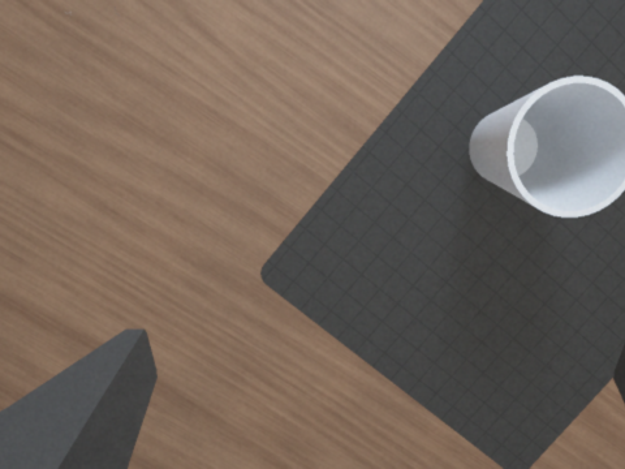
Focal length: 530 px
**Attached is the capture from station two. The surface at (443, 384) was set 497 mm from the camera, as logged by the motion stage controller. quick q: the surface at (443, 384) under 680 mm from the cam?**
yep

